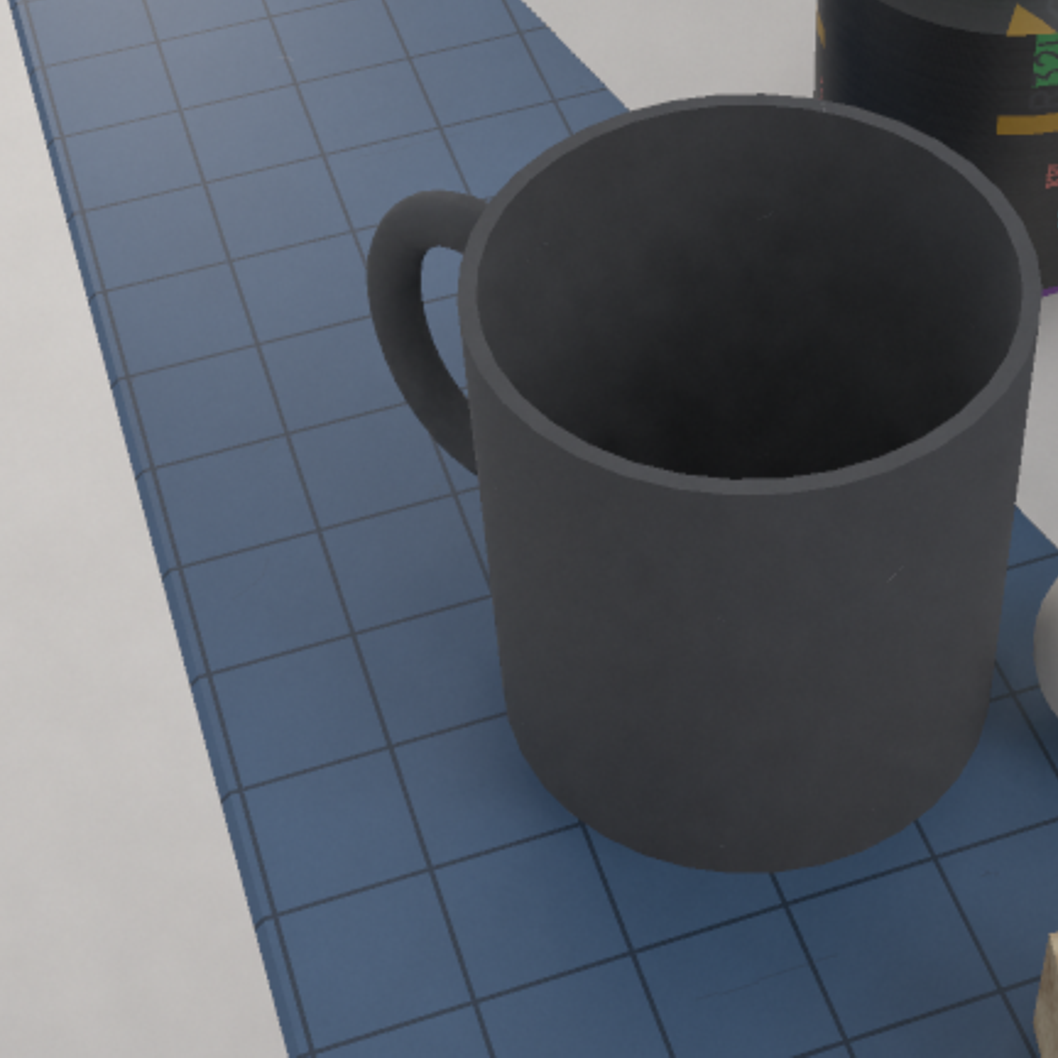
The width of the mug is 4 inches.
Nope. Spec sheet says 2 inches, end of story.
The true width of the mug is 2 inches.
